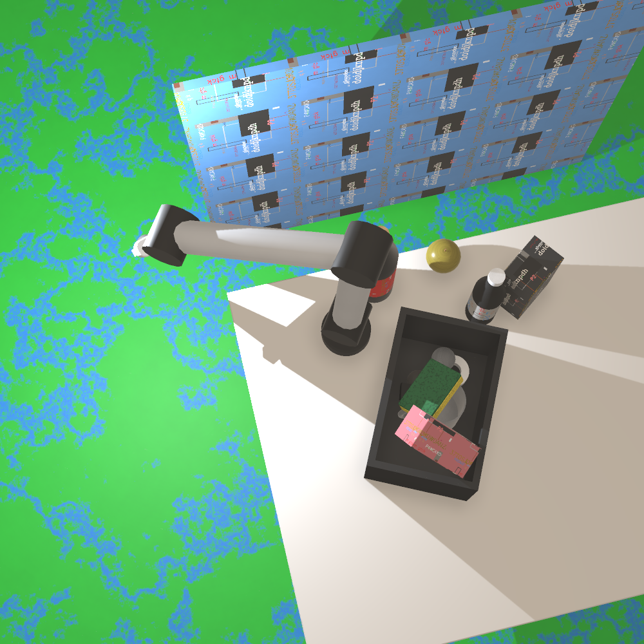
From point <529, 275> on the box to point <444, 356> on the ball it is 0.22 metres.
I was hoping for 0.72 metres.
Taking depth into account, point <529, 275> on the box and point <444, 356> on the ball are 0.22 metres apart.
